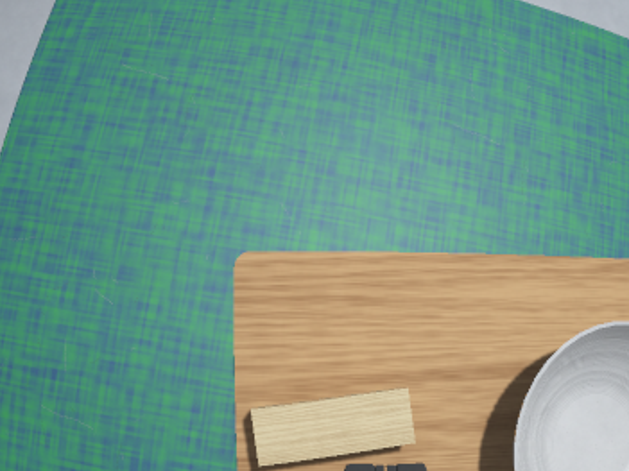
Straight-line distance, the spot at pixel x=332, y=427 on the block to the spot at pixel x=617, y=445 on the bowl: 24.7 centimetres.
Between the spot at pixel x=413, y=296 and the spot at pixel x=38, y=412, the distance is 30.3 centimetres.
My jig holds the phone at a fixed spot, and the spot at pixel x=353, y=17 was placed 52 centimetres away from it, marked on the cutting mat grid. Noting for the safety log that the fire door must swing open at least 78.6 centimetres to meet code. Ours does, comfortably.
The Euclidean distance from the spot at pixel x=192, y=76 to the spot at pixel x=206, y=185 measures 9.7 centimetres.
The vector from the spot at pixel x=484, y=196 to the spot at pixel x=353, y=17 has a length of 19.4 centimetres.
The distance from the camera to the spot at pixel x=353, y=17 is 52 centimetres.
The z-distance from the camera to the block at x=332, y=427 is 40.7 centimetres.
